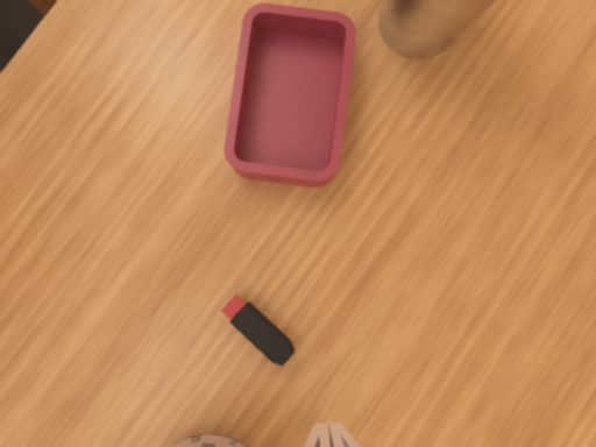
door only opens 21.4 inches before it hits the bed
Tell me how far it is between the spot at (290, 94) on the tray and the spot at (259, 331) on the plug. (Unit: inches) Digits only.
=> 5.6
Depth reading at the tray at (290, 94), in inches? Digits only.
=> 10.4
